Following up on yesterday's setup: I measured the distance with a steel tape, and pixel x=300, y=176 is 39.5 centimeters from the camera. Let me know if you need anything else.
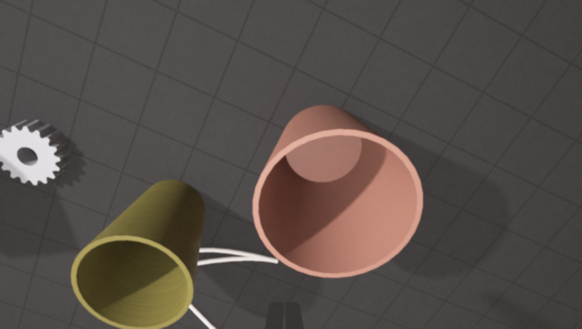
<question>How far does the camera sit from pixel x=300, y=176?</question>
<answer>The depth is 39.5 centimeters.</answer>
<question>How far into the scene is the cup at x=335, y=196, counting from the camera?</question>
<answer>37.5 centimeters.</answer>
